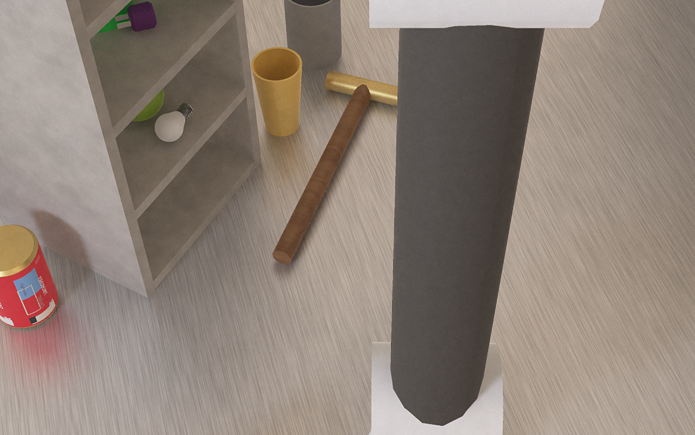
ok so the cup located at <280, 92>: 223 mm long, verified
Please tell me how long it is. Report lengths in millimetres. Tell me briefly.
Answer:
The overall length of the cup located at <280, 92> works out to 223 mm.
